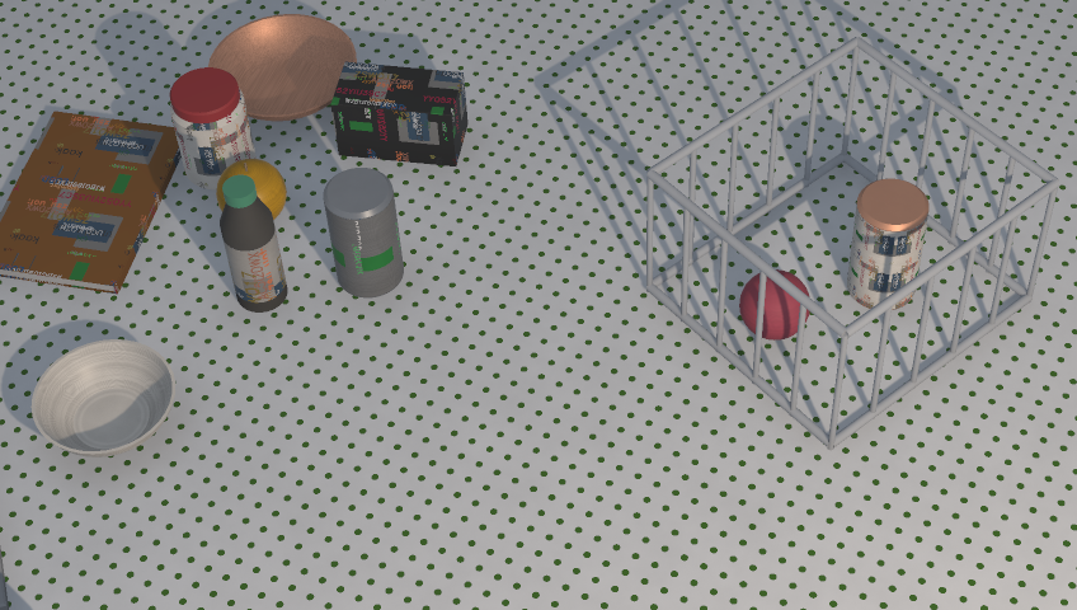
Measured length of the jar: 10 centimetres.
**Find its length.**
10 centimetres

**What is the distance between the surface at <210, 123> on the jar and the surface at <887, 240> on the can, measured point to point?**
65 centimetres

